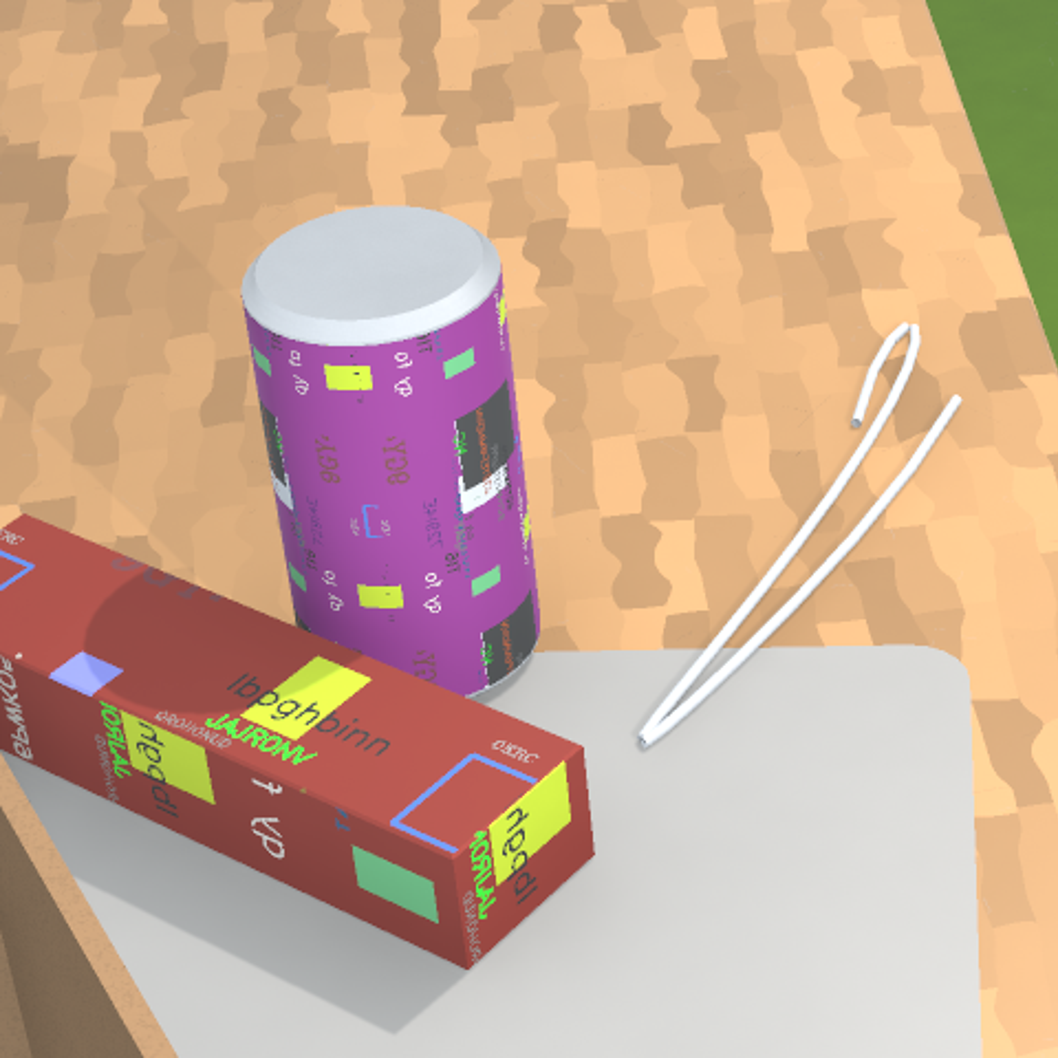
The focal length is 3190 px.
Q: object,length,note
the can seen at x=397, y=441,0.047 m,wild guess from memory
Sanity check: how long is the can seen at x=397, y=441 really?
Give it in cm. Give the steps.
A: Depth ≈ 83.4 cm
Edge pixels: (362, 207), (416, 676)
Size in the image = √((416 − 362)² + (676 − 207)²) = 472 px
Actual size = depth × size in the image ÷ focal length = 83.4 × 472 ÷ 3190 = 12.3 cm
